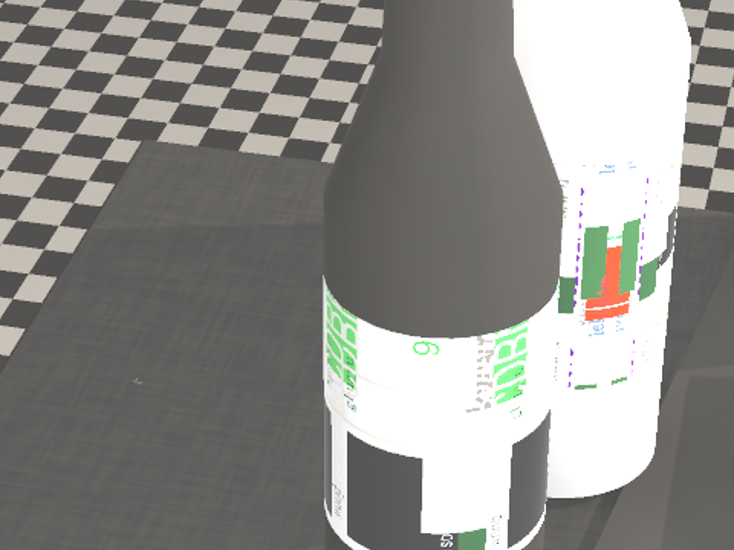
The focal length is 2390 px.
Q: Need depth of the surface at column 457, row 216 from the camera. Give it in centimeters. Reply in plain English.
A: Looks like 56.7cm.
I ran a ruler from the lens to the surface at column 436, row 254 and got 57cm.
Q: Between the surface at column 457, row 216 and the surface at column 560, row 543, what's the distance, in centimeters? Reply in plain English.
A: Straight line: 16.3cm.
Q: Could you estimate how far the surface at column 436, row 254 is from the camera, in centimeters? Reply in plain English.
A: It's 57cm away.
